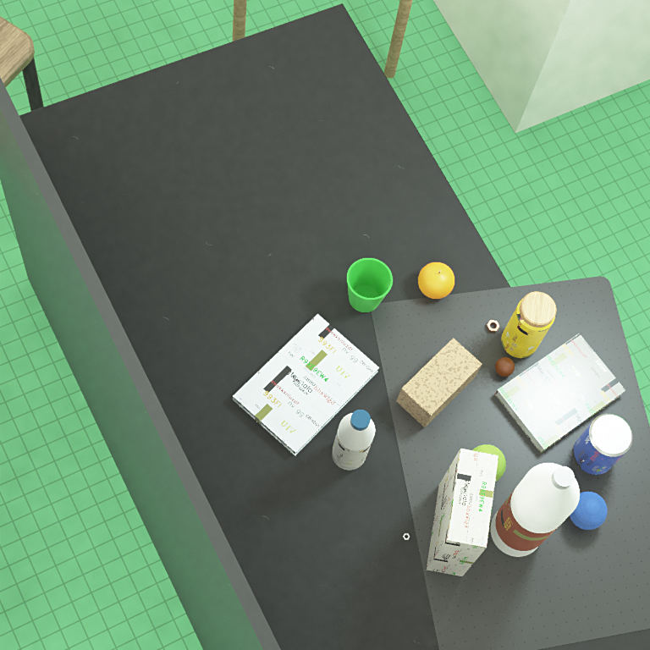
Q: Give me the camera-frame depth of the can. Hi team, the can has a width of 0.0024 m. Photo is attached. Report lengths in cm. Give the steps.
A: 0.0024 m can't be right, so I'll go by the picture.
True size ≈ 7.0 cm
Opposite edges: (586, 428), (618, 459)
Size in pixels = √((618 − 586)² + (459 − 428)²) = 45 px
Focal length ≈ 1310 px
Distance = focal length × true size ÷ size in pixels = 1310 × 7.0 ÷ 45 = 203.8 cm
